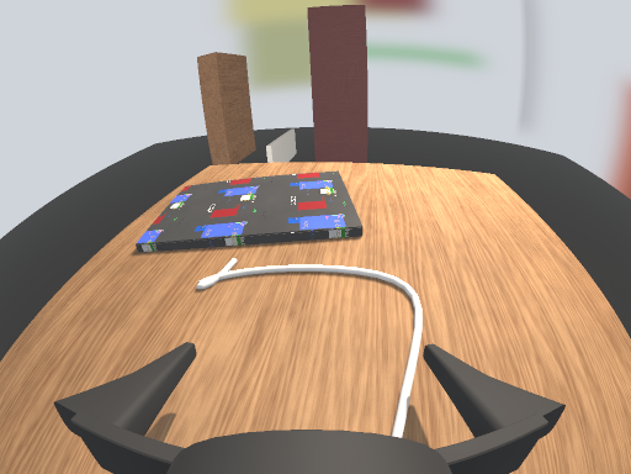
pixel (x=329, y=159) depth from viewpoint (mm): 2502
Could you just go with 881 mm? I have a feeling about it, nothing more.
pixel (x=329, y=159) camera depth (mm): 2502
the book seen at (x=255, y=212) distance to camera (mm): 262
